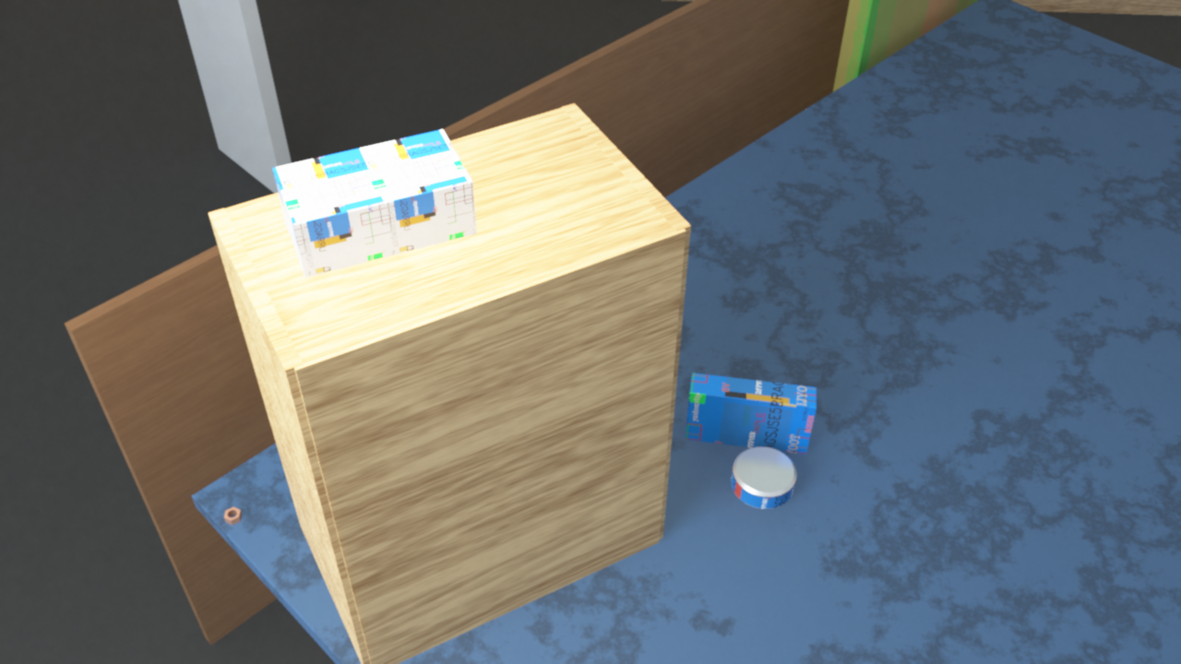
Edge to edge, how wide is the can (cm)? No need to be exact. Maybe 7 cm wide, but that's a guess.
Approximately 8 cm
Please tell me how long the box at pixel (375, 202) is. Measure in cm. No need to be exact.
Approximately 17 cm
